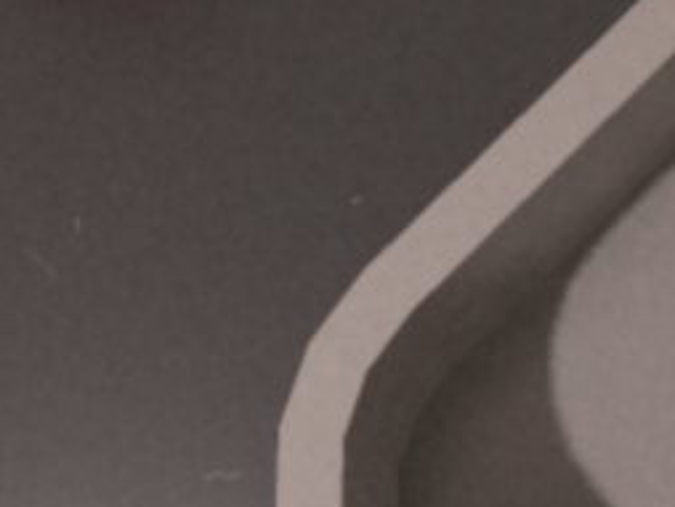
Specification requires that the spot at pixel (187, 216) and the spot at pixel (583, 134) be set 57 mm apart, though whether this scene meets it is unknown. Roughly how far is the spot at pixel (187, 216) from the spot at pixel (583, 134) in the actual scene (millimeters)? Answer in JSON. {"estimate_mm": 74}
